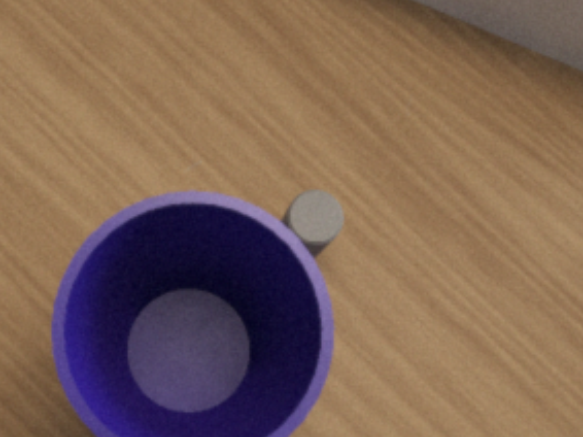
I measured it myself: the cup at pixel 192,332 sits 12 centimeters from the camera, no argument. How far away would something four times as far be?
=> 48 centimeters
